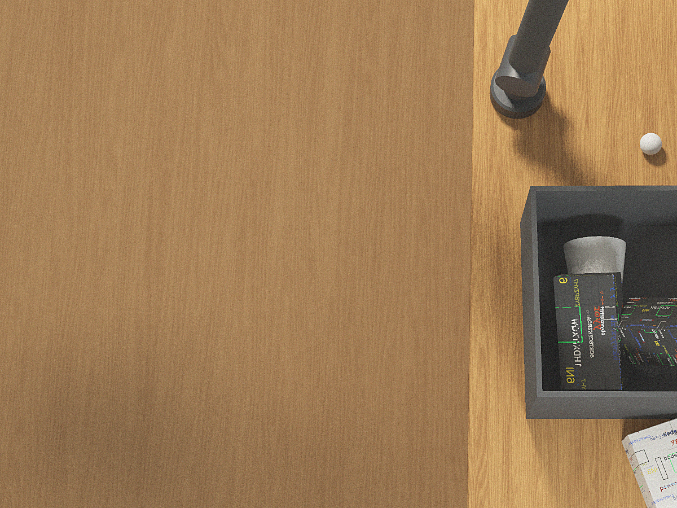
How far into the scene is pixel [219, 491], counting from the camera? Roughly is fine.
3 m
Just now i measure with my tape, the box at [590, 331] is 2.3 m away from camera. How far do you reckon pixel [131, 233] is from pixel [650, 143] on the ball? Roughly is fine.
1.4 m
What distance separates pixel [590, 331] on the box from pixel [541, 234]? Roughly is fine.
0.2 m
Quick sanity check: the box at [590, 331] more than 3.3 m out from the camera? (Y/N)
N
